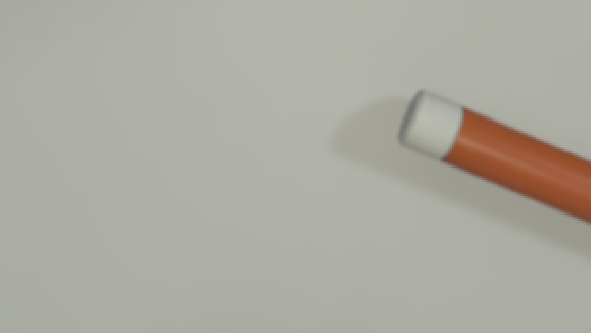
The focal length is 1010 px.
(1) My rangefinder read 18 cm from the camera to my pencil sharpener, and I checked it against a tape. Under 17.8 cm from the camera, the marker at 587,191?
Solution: No.
